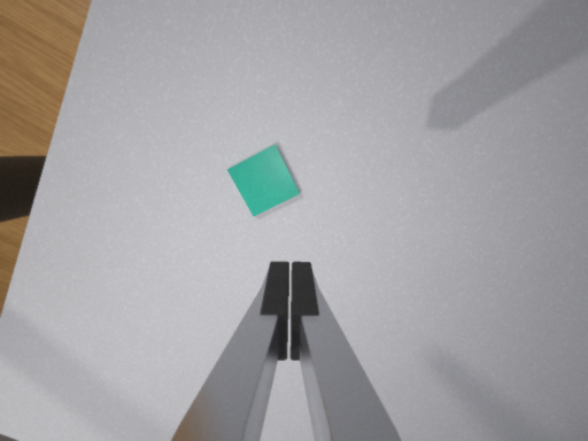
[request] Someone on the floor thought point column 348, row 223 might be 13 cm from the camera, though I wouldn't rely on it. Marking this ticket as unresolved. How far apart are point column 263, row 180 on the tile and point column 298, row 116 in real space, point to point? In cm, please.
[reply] 6.1 cm
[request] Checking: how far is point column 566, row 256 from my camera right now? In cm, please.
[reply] 23.3 cm
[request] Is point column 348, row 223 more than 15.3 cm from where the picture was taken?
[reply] Yes
